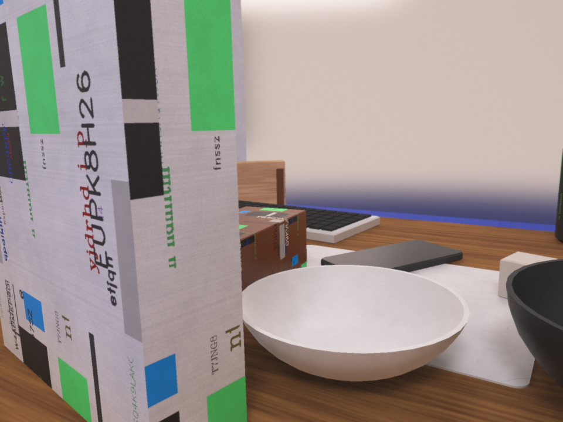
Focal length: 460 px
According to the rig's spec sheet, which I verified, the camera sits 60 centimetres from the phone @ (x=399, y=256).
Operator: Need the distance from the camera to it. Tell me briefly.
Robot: I'll go with the given 60 centimetres.
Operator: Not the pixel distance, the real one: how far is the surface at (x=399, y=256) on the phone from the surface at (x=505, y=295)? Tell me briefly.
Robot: Straight line: 15 centimetres.
